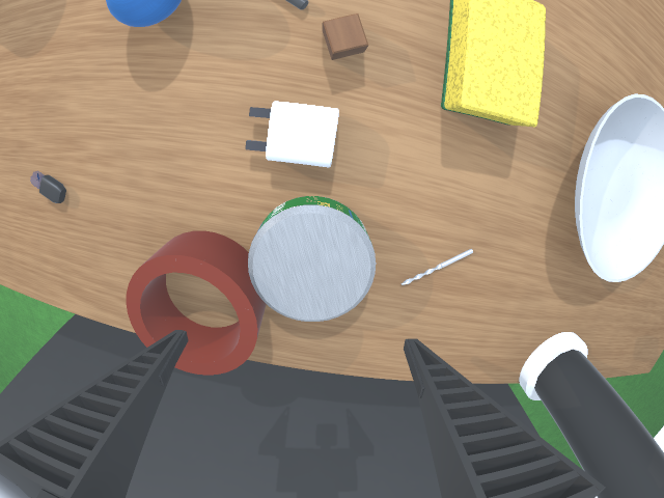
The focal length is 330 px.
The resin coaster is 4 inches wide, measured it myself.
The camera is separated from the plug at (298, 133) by 7 inches.
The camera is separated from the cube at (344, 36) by 7 inches.
